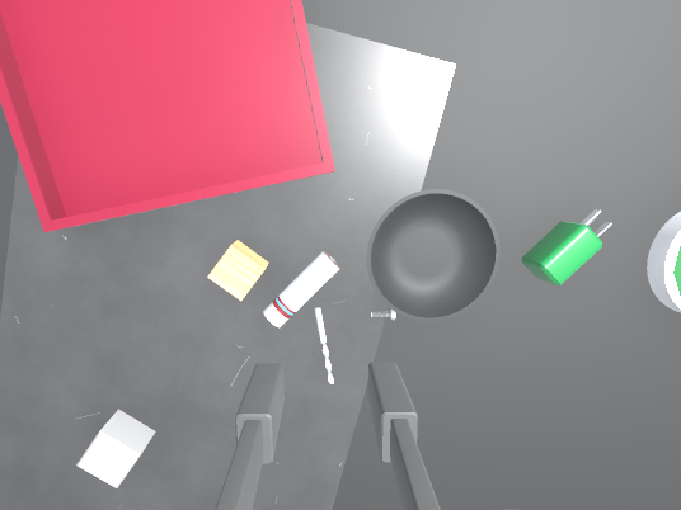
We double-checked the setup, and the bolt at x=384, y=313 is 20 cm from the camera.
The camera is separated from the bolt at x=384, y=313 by 20 cm.
